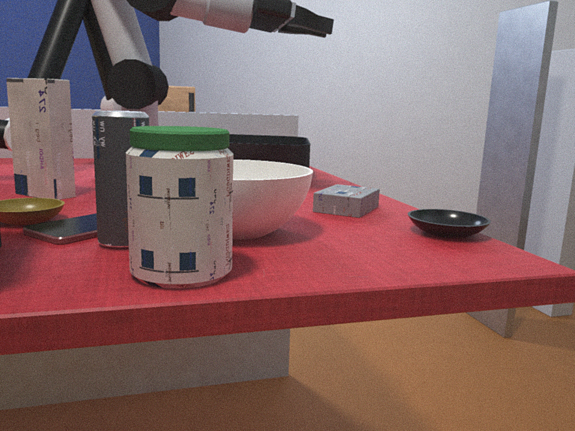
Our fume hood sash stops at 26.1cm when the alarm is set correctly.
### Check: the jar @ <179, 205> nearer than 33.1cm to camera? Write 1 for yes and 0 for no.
0

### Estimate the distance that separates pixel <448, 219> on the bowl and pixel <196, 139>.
About 38.8cm.

